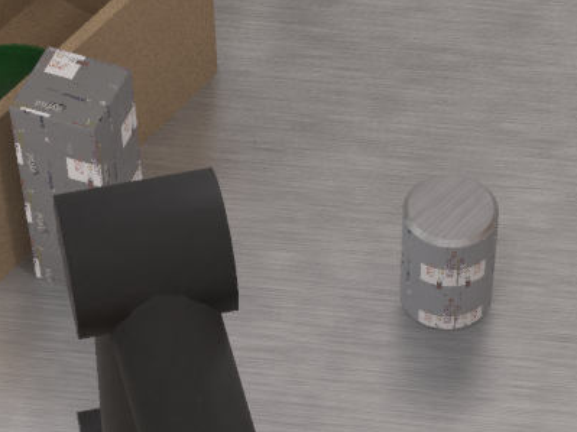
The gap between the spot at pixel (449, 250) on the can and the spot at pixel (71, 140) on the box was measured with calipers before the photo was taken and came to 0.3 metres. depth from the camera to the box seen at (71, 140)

approx. 1.75 metres

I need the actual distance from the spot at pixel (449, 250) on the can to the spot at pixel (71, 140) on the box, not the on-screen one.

0.3 metres

